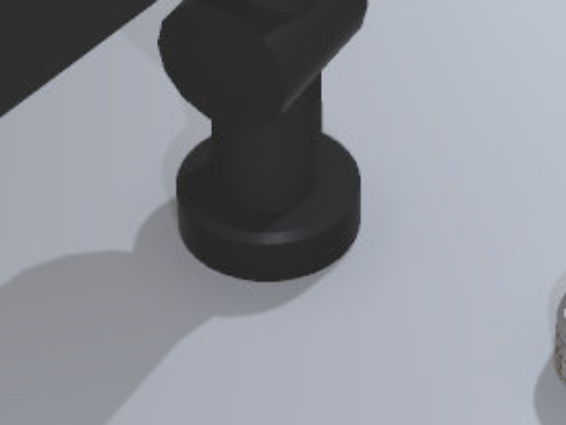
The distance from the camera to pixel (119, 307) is 4.5ft.
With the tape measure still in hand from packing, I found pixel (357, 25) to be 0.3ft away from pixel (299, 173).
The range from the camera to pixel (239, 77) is 4.6ft.
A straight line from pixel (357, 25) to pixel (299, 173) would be 0.3ft long.
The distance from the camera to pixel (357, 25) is 4.8ft.
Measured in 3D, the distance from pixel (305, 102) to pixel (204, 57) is 0.2ft.
